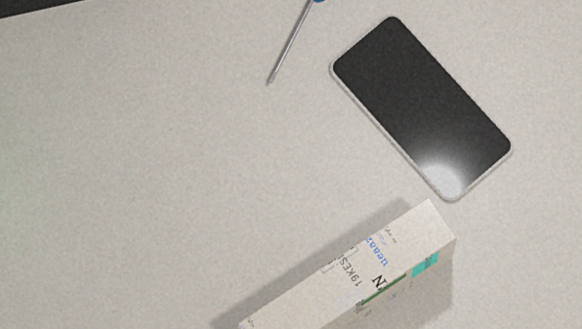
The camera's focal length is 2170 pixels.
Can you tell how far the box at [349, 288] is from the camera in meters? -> 1.63 m
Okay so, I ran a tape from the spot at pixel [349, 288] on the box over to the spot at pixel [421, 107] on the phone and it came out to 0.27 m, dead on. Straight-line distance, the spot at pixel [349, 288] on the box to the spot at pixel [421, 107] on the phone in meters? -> 0.27 m
